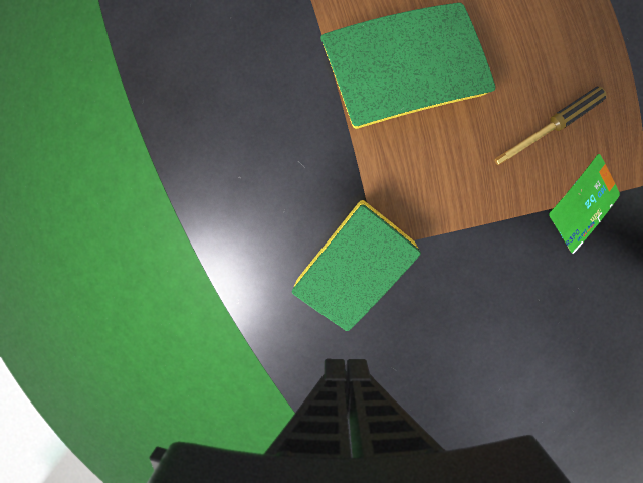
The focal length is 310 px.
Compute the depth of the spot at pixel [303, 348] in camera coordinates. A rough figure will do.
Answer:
11 inches
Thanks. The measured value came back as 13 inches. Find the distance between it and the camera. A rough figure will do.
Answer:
13 inches
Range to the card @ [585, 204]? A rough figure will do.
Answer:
10 inches
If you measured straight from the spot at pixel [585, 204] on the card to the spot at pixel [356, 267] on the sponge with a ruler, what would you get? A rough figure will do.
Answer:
10 inches
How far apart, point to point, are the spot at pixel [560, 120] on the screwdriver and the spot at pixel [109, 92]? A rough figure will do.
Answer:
72 inches
